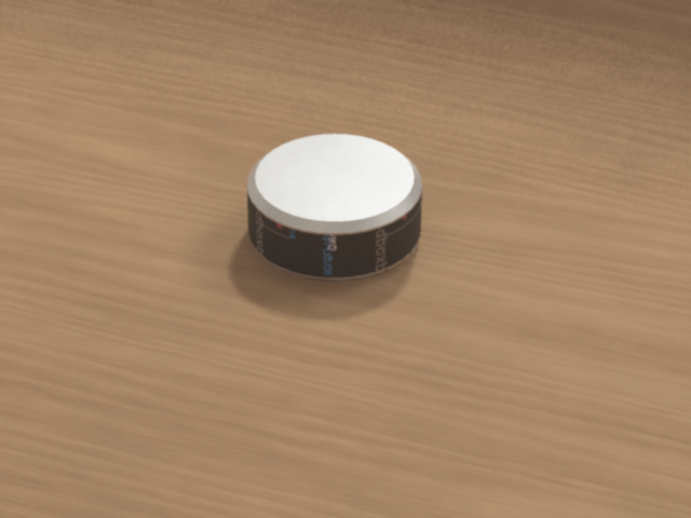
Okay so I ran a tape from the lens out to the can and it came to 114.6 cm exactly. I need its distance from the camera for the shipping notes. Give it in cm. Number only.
114.6
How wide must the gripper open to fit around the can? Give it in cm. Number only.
8.4
